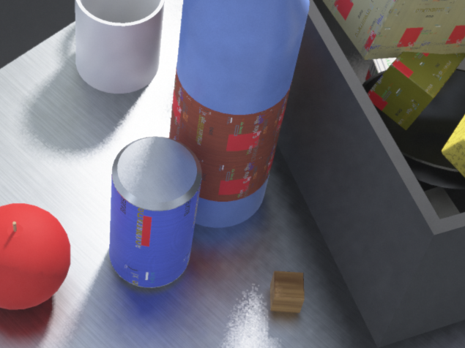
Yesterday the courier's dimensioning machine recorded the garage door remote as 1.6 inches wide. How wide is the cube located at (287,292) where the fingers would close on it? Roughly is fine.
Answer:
1 inch
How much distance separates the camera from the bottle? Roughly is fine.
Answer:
27 inches
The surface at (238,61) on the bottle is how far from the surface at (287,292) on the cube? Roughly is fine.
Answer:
8 inches
